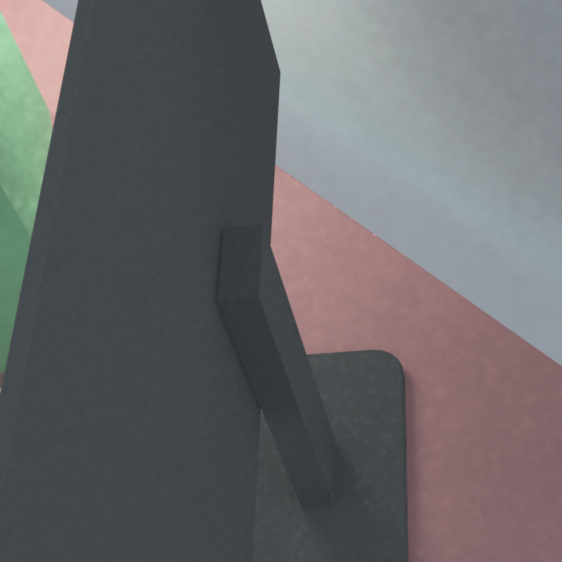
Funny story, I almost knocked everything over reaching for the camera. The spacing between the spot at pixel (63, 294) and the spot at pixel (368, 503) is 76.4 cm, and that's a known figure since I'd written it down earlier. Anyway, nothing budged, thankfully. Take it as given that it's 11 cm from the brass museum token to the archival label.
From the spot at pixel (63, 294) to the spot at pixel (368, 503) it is 76.4 cm.
